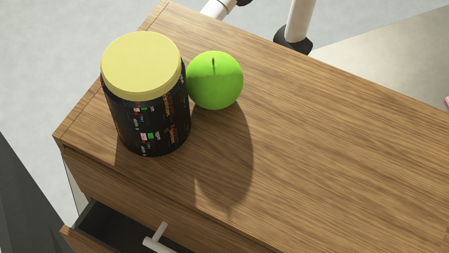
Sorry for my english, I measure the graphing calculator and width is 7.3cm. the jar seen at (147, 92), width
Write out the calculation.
Depth ~ 56.2 cm
Edges: (109, 107), (186, 80)
Span in the image = sqrt((186 - 109)**2 + (107 - 80)**2) = 82 px
Focal length ~ 550 px
Physical span = depth * span in the image / focal length = 56.2 * 82 / 550 = 8.4 cm
